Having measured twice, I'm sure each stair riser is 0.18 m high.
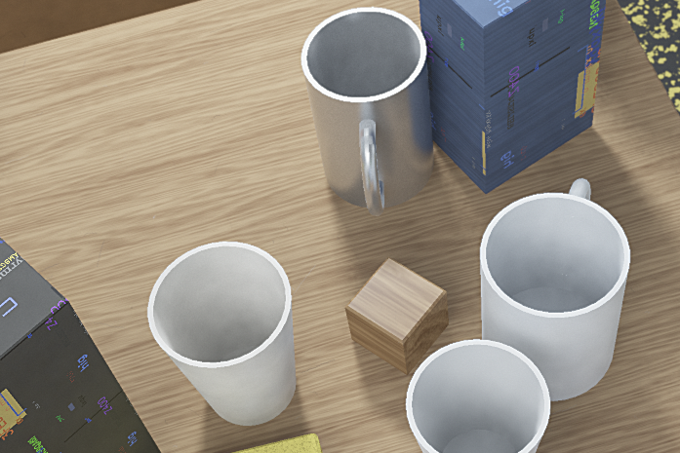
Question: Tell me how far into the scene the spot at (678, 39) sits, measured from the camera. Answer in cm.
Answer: approximately 183.9 cm

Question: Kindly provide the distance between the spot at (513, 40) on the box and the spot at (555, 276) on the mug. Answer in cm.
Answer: approximately 15.3 cm

